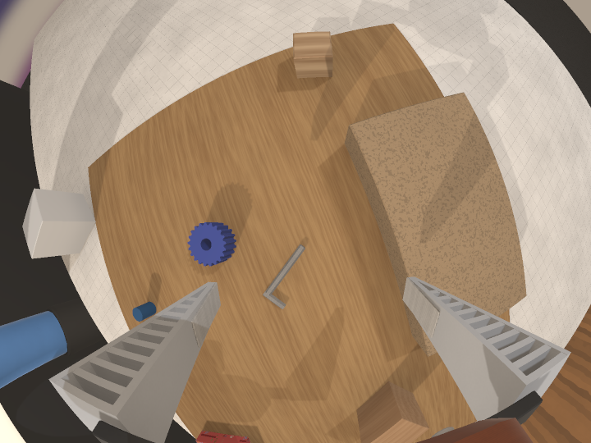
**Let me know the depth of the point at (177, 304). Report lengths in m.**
0.095 m

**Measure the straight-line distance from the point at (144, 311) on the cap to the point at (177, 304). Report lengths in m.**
0.15 m

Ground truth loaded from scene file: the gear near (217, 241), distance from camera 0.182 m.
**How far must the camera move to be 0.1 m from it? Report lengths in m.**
0.082 m

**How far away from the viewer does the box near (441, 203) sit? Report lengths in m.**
0.145 m

